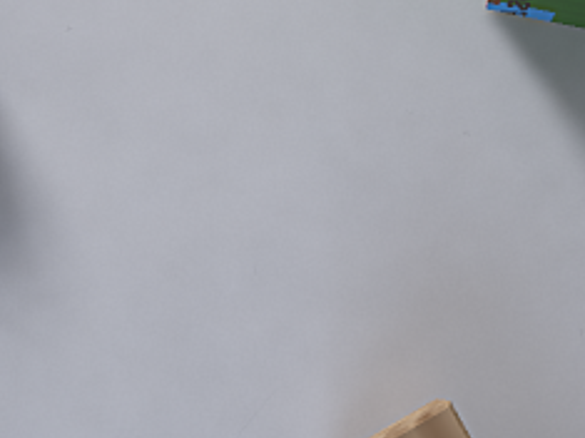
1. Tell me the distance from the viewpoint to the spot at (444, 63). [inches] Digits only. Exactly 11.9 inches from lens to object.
11.9
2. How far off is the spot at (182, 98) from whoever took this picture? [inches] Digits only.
12.1
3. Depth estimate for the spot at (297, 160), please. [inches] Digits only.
11.8
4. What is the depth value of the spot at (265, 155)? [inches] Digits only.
11.8
